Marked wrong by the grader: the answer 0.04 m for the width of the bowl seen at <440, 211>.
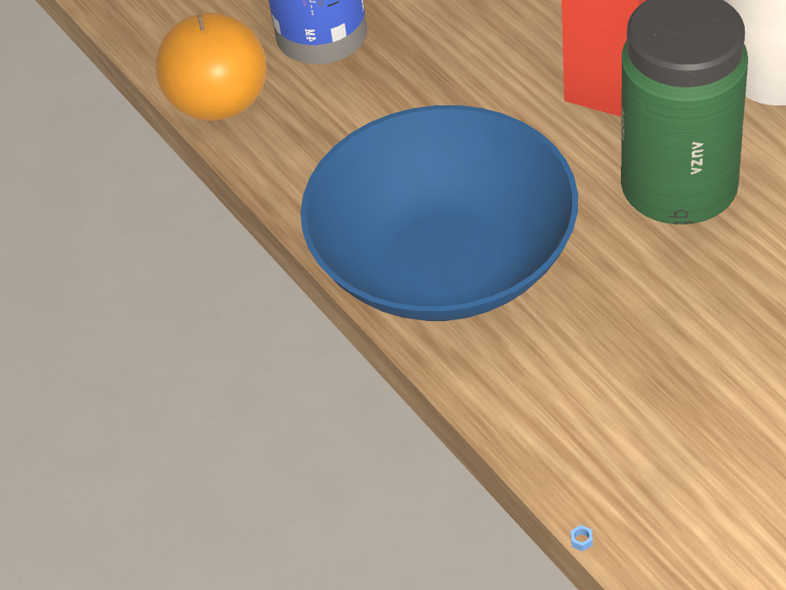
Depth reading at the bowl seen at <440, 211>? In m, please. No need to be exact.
about 0.96 m

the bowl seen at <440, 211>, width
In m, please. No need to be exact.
about 0.14 m

